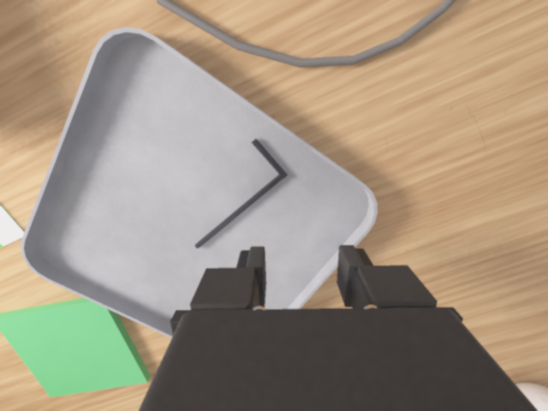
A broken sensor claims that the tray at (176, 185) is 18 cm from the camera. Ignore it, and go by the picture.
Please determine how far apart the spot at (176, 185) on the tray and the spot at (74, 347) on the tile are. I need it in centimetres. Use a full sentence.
The distance from the spot at (176, 185) on the tray to the spot at (74, 347) on the tile is 16.7 cm.
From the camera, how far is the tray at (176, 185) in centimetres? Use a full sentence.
The depth at the tray at (176, 185) is 17.2 cm.
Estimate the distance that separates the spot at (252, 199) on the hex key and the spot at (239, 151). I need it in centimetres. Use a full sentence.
Measured in 3D, the distance from the spot at (252, 199) on the hex key to the spot at (239, 151) is 3.1 cm.
